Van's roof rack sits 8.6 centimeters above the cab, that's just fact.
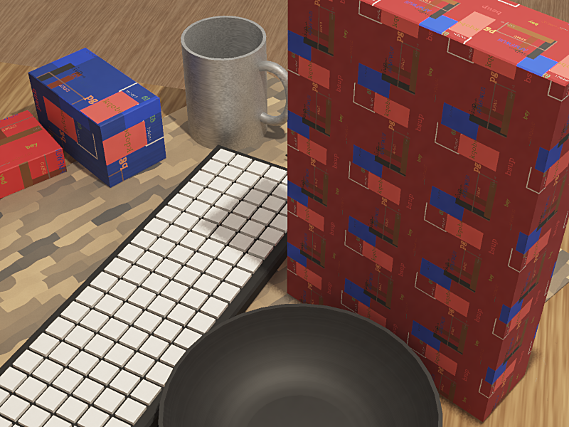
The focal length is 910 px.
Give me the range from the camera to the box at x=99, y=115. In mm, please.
The range from the camera to the box at x=99, y=115 is 827 millimeters.
